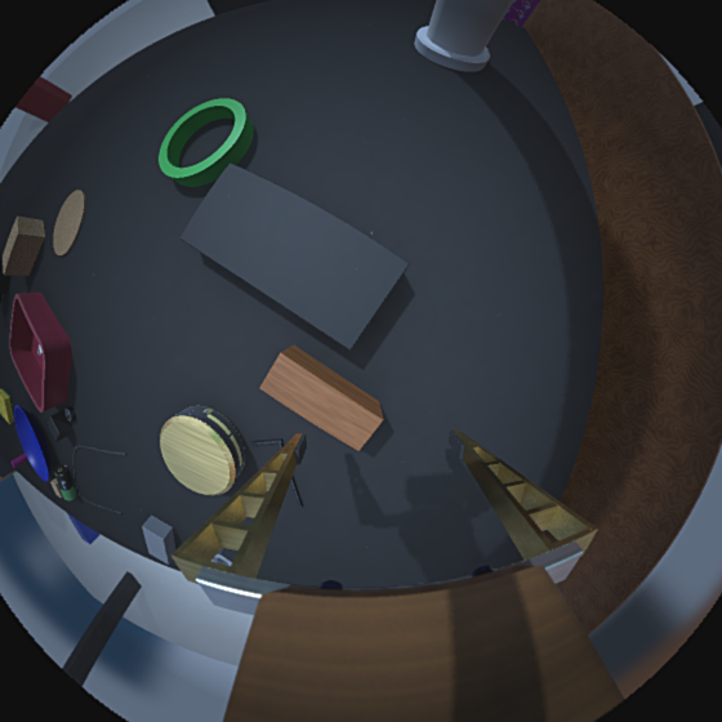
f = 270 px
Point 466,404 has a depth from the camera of 0.227 m.
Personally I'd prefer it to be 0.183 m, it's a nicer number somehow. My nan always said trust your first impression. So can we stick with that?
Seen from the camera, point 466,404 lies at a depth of 0.227 m.
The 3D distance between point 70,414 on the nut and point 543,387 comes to 0.605 m.
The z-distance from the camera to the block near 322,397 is 0.179 m.
